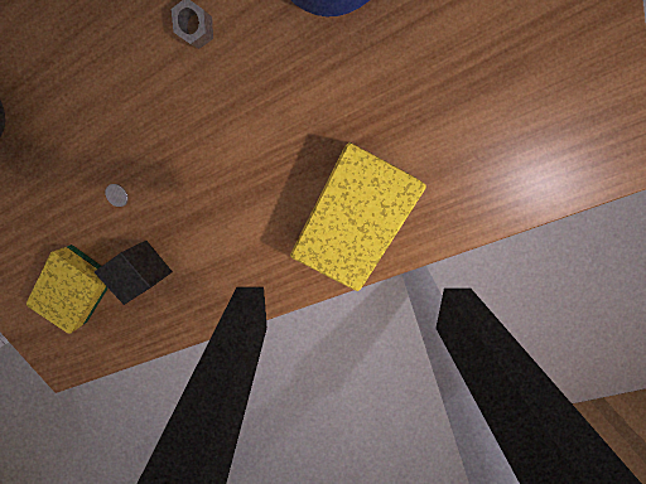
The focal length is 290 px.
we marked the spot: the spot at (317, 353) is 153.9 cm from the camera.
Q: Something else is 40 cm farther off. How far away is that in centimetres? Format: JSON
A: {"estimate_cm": 193.9}
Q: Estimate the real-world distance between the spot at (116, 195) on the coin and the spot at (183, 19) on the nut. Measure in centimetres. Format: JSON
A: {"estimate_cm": 21.6}
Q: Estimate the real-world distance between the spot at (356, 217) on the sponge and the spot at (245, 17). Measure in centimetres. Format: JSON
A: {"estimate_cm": 22.5}
